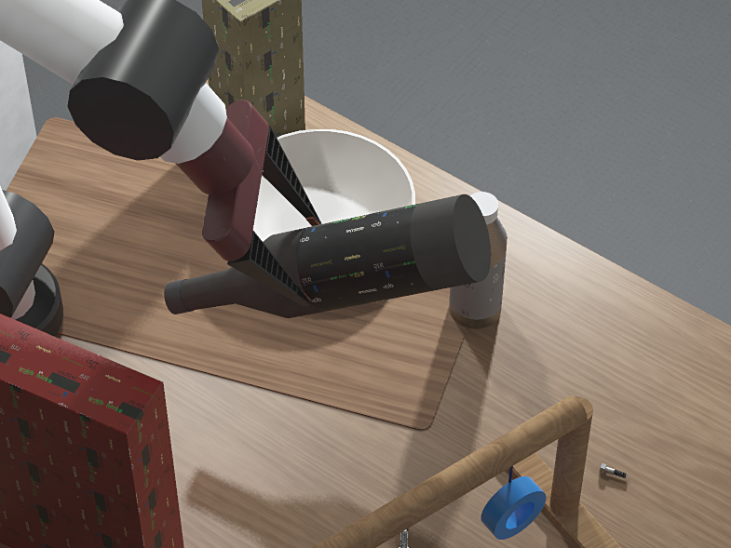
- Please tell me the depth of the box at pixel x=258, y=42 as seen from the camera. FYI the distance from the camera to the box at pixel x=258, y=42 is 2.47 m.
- 2.47 m
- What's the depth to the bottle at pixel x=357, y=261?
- 2.13 m
